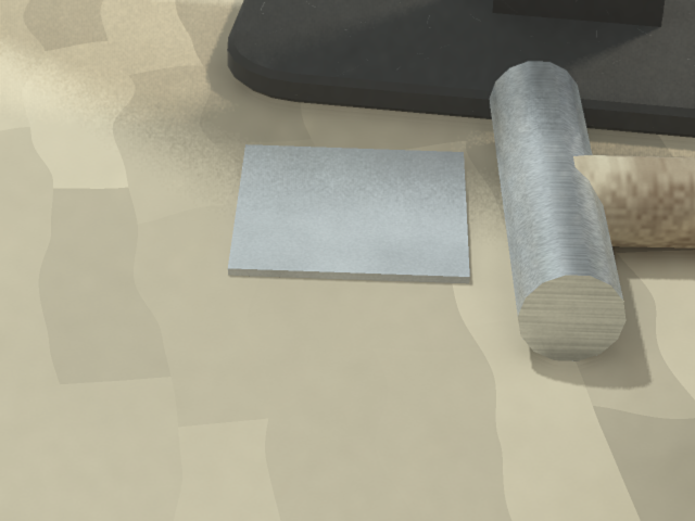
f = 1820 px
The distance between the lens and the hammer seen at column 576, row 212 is 0.467 m.
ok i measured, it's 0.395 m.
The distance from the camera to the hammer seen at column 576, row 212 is 0.395 m.
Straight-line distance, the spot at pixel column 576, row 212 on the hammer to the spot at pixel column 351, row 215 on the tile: 0.06 m.
